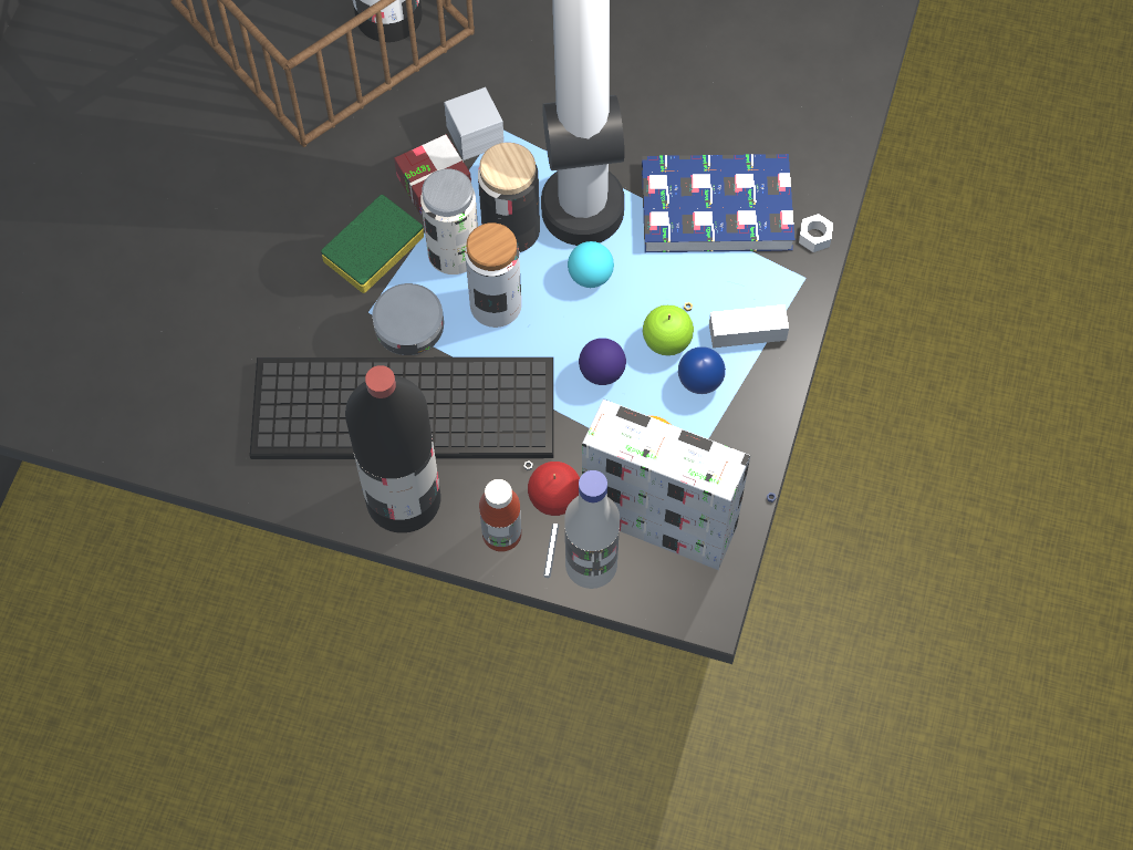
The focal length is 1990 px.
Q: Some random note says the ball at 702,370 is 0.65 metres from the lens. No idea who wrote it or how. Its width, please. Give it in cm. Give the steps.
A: Distance from the camera ≈ 234.6 cm
Opposite edges: (678, 370), (725, 370)
Size in pixels = 725 − 678 = 47 px
Real size = distance from the camera × size in pixels ÷ focal length = 234.6 × 47 ÷ 1990 = 5.5 cm
